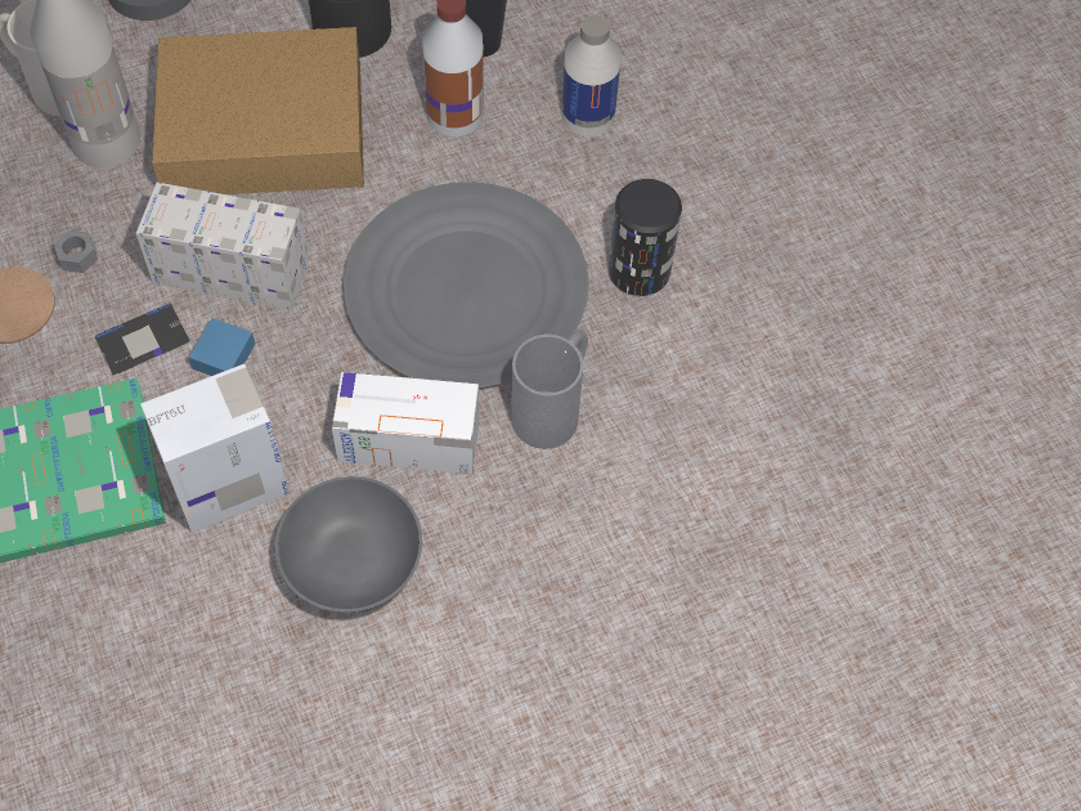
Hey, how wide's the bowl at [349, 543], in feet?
0.4 feet
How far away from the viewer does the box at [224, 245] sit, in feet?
5.2 feet
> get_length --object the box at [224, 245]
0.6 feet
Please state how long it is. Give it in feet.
0.6 feet
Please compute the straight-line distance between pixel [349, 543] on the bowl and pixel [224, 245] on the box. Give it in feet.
1.1 feet
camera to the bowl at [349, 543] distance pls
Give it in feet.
5.2 feet
